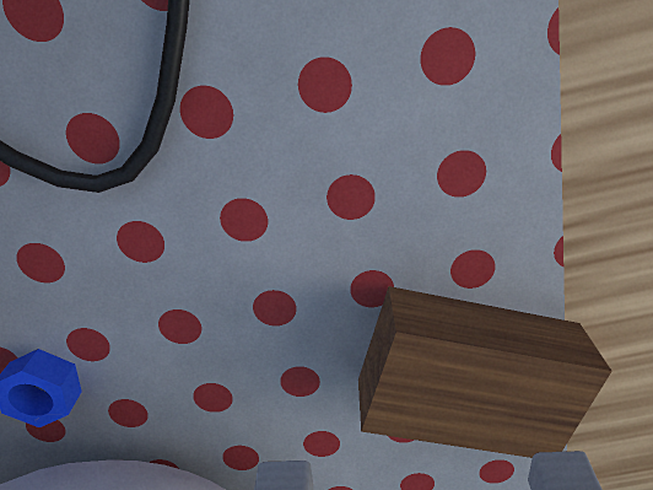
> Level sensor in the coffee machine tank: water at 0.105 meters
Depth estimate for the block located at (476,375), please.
about 0.139 meters
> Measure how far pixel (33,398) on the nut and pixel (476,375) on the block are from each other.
about 0.132 meters
